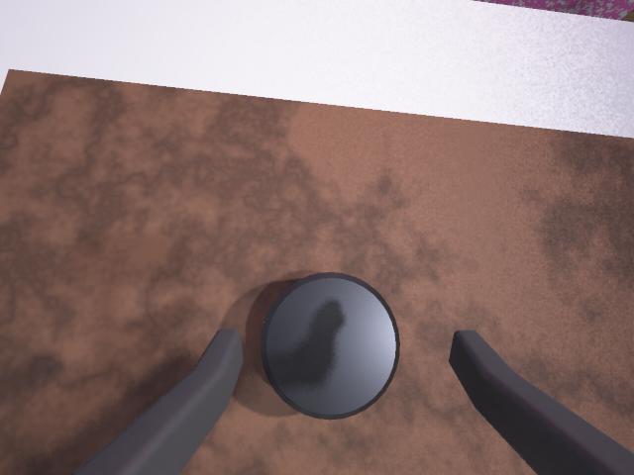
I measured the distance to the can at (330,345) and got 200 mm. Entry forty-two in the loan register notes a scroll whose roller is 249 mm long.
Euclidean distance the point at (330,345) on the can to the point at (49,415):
208 mm.
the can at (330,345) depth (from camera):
200 mm.
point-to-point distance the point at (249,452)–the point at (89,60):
359 mm.
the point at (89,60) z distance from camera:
274 mm.
